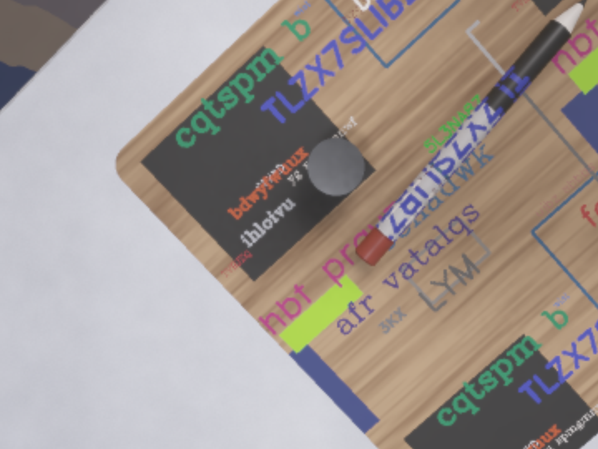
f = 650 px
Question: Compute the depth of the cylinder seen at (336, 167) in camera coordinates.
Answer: 26 centimeters

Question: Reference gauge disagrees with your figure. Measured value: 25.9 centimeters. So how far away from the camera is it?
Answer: 25.9 centimeters

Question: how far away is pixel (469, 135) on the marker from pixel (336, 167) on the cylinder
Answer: 5.9 centimeters

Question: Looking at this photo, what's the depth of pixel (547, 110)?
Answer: 27.5 centimeters

